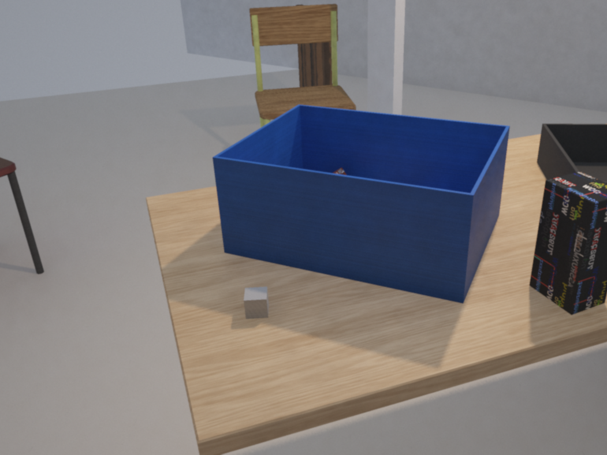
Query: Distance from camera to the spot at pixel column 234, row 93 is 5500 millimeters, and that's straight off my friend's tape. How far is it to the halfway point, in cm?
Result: 275 cm
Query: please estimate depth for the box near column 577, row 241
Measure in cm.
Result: 89.2 cm
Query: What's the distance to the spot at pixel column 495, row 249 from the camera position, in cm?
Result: 113.5 cm
